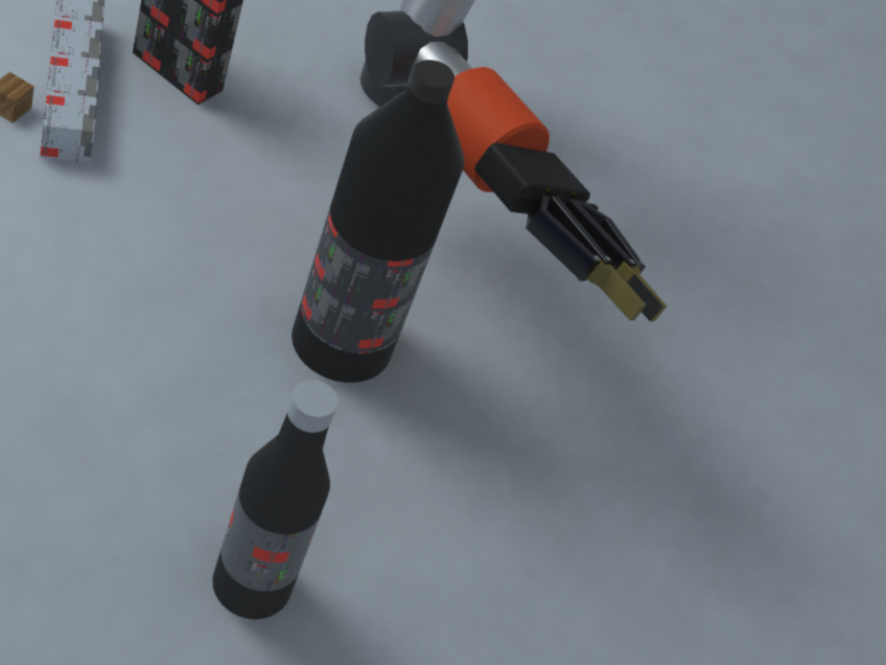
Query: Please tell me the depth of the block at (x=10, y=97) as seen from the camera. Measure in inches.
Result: About 58.8 inches.
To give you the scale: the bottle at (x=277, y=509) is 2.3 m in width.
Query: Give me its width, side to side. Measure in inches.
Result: That 2.3 m doesn't fit this picture. I'd estimate 2.3 inches.
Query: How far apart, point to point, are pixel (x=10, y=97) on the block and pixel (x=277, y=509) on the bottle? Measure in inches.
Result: About 21.4 inches.
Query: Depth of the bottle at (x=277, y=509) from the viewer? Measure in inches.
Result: About 44.7 inches.
